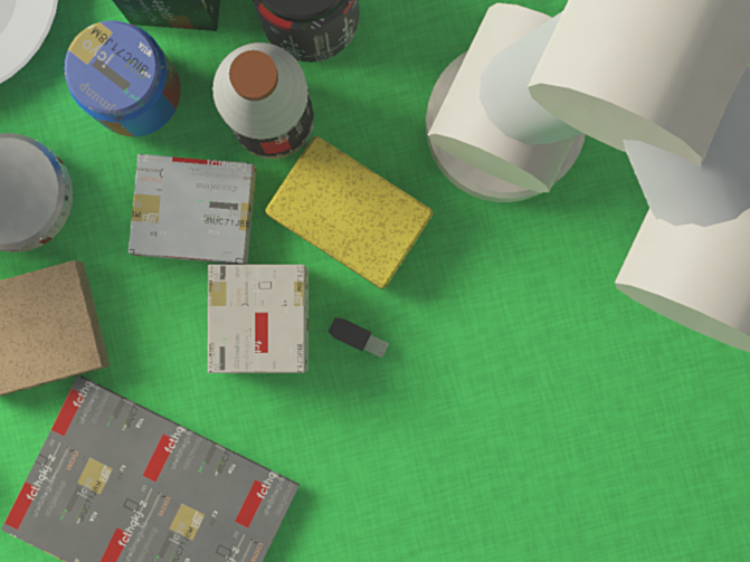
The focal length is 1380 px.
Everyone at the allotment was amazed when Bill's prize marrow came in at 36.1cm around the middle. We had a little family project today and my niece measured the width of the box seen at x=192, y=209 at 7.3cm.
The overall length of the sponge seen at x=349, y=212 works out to 8.7cm.
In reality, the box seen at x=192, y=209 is 7.3cm wide.
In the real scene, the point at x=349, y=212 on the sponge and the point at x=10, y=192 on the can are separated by 21cm, point to point.
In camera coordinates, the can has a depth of 85.3cm.
